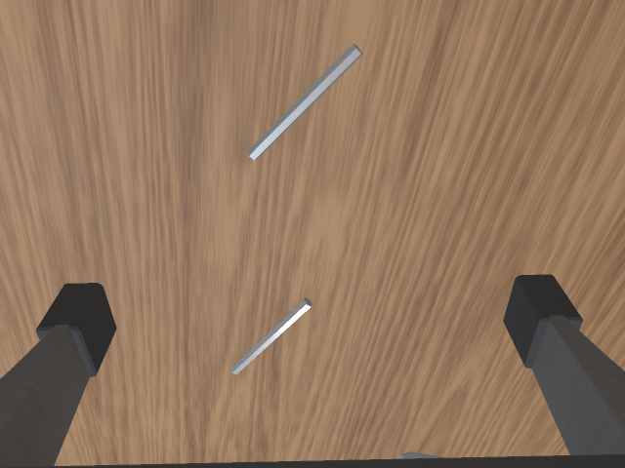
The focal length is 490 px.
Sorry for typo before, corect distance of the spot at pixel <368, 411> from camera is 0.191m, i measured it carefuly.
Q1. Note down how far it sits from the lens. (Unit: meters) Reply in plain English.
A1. The stated value is 0.191m.

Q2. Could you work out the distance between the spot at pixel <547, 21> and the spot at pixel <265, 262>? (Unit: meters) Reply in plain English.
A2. It comes to 0.094m.

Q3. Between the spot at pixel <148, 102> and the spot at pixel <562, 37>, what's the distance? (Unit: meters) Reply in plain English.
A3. Straight line: 0.096m.

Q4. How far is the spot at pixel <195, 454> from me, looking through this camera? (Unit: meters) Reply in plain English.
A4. Depth: 0.203m.

